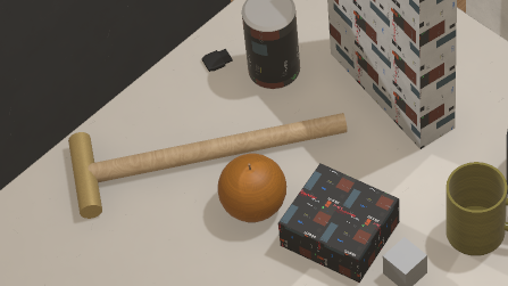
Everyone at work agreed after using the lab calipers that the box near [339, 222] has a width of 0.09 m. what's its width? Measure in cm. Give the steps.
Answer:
Physical span ≈ 9.0 cm (given)
There's nothing to calculate: the width is 9.0 cm.
